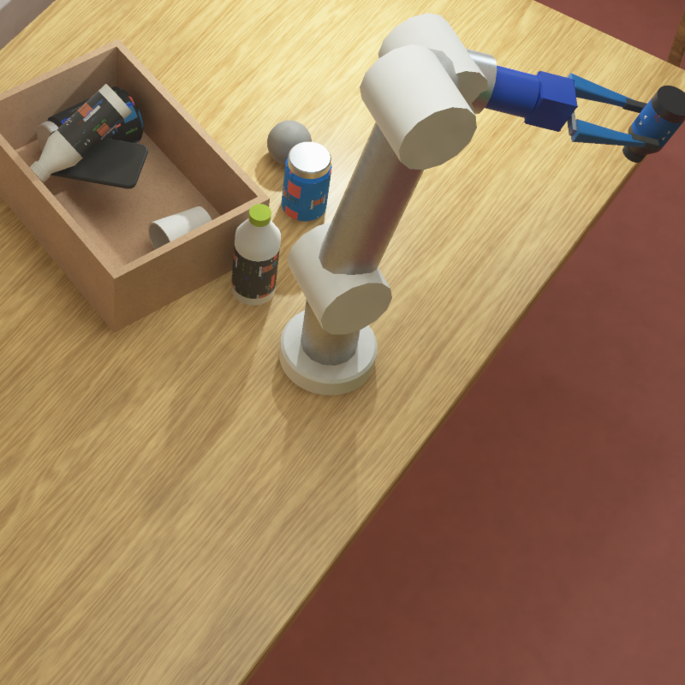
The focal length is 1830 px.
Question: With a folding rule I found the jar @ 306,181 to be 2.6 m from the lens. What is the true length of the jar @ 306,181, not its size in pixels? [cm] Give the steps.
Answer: Depth ≈ 260.0 cm (as stated)
Edge pixels: (301, 220), (311, 142)
Span in the image = √((311 − 301)² + (220 − 142)²) = 79 px
Actual span = depth × span in the image ÷ focal length = 260.0 × 79 ÷ 1830 = 11.2 cm
